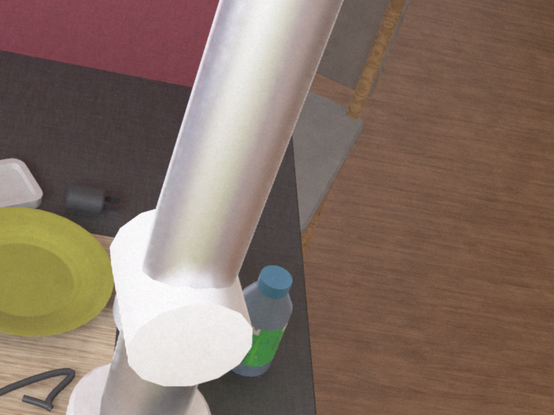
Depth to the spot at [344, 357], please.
252.1 cm.
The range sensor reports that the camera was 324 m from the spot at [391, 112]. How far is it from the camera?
About 324 cm, going by the photo. Is 324 m a typo?
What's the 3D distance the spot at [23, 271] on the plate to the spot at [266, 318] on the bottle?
24.7 cm.
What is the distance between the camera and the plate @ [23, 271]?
115.7 cm.
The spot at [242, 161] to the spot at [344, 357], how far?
176.2 cm.
